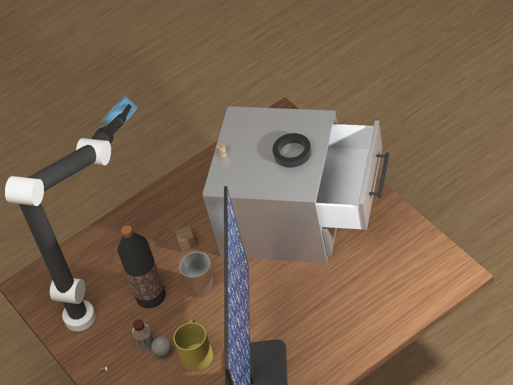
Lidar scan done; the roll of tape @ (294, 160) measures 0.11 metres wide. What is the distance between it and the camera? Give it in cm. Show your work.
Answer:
Actual span ≈ 11.0 cm, as given
Edges: (272, 150), (311, 150)
Span in pixels = 311 - 272 = 39 px
Focal length ≈ 1390 px
Depth = focal length · actual span / span in pixels = 1390 · 11.0 / 39 = 392.1 cm
